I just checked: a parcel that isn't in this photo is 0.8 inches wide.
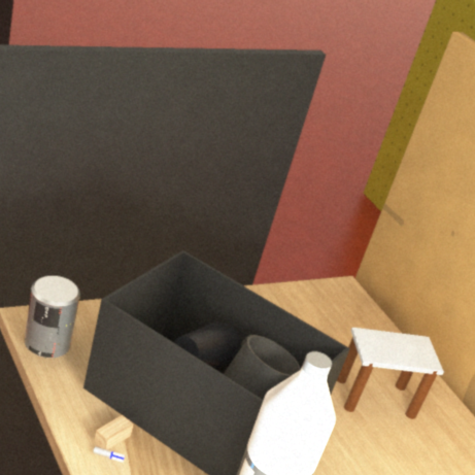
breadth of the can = 2.8 inches
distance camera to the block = 54.9 inches
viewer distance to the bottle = 46.5 inches
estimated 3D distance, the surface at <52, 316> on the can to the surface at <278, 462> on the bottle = 17.8 inches
